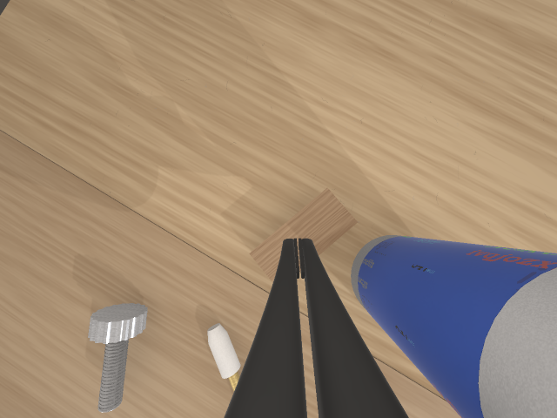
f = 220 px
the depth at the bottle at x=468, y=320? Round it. 0.05 metres
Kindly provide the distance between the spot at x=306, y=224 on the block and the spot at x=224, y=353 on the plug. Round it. 0.09 metres
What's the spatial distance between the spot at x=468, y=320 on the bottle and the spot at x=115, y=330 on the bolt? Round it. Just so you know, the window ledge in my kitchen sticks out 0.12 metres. 0.16 metres
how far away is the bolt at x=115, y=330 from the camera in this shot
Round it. 0.12 metres
